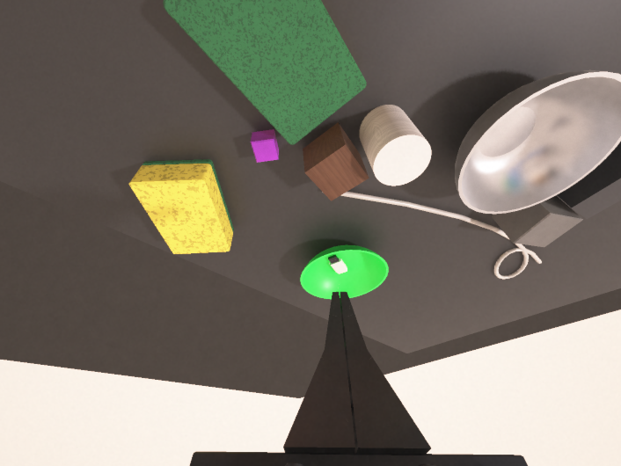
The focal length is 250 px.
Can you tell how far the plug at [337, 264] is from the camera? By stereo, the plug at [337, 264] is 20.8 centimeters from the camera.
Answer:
20.8 centimeters
